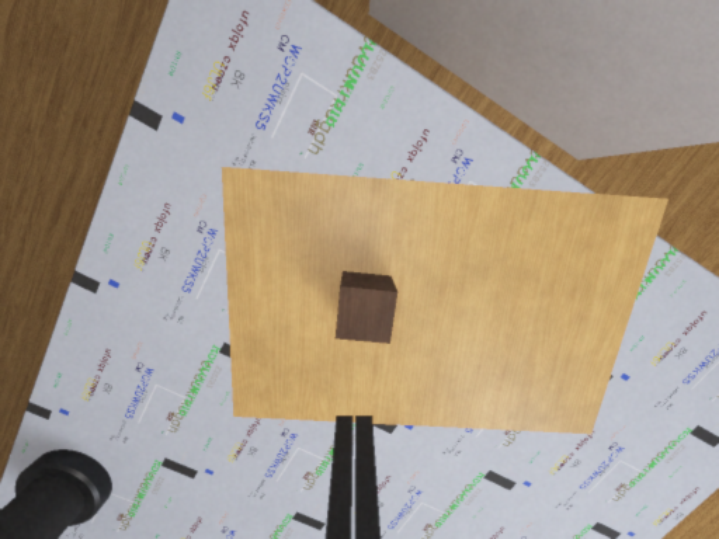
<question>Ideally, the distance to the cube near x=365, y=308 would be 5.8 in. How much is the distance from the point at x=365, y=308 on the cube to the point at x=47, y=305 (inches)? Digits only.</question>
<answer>53.9</answer>
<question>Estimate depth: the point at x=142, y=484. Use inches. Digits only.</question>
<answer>13.8</answer>
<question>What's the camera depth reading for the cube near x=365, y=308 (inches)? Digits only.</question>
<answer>9.6</answer>
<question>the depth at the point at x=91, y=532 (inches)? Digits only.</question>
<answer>14.5</answer>
